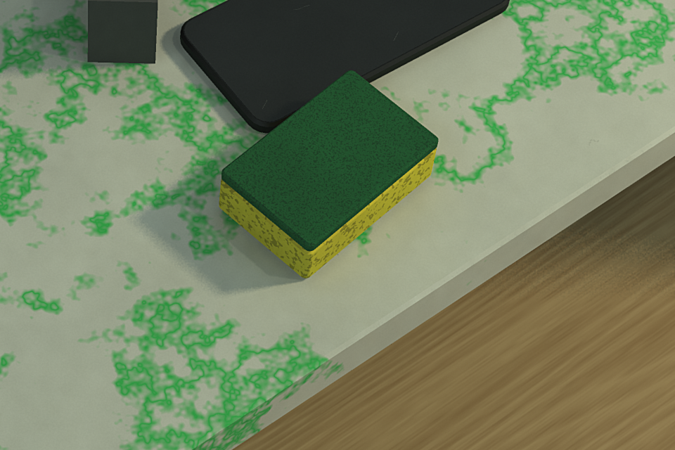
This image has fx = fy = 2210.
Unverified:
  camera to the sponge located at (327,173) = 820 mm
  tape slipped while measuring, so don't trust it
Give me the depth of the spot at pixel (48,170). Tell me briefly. The depth is 1038 mm.
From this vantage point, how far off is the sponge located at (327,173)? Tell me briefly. Roughly 1016 mm from the viewpoint.
